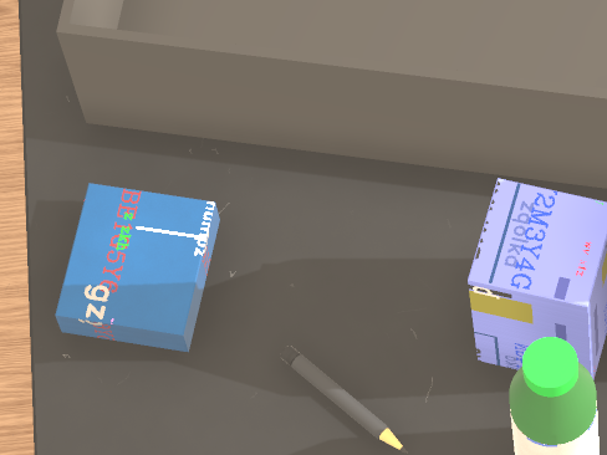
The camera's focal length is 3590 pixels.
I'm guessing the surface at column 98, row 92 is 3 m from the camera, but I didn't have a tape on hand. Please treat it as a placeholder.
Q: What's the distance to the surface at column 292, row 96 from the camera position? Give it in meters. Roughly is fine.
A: roughly 2.1 m
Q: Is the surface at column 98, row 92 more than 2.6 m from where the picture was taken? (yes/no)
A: no
